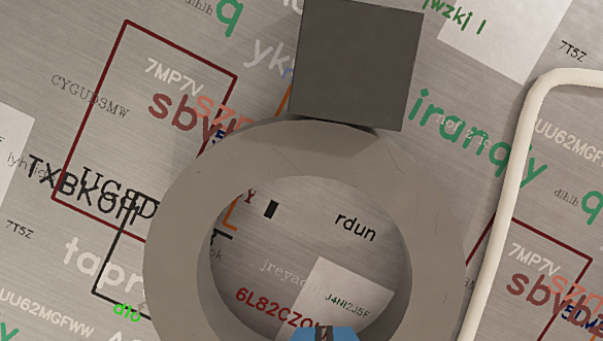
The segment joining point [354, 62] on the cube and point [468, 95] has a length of 58 mm.
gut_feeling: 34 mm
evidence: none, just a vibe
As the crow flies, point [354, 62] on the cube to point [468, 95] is 58 mm.
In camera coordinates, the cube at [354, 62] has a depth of 173 mm.
